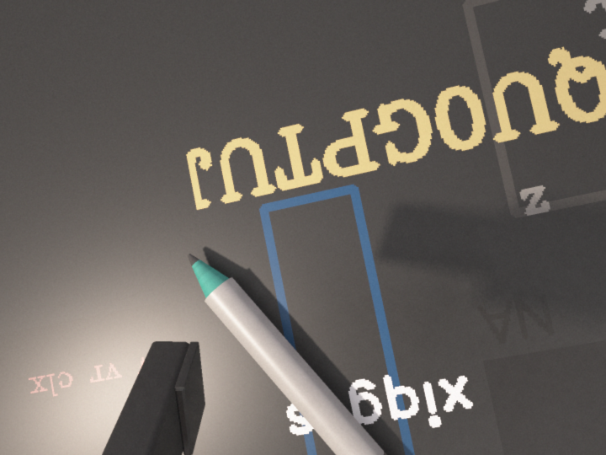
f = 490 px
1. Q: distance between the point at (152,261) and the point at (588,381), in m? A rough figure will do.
0.17
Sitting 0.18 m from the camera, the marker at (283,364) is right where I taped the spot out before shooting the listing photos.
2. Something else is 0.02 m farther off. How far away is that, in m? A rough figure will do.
0.2
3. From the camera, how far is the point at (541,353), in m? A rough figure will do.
0.18
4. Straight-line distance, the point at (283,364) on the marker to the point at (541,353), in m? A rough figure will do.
0.1
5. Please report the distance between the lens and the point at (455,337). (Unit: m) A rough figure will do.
0.19
